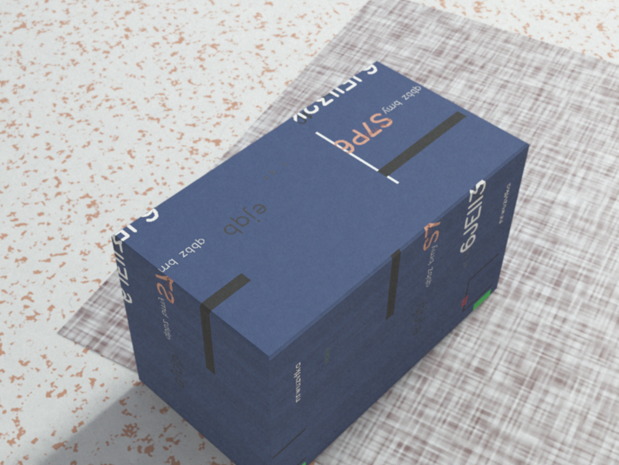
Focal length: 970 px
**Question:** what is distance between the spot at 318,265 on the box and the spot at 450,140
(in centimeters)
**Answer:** 7.1 centimetres

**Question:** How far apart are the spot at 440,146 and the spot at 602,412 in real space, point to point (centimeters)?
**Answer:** 10.8 centimetres

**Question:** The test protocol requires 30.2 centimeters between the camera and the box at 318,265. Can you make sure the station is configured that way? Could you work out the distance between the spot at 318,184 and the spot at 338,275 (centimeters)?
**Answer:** 3.8 centimetres

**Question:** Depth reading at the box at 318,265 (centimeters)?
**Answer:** 28 centimetres

